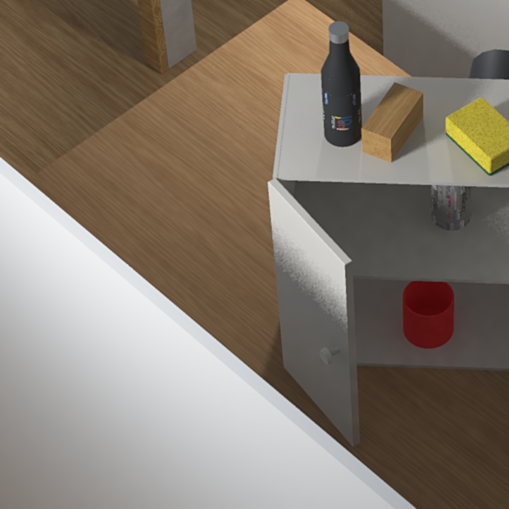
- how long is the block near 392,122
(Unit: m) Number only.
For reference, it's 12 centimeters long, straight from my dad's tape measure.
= 0.12
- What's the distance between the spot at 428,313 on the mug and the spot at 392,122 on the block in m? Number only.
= 0.52
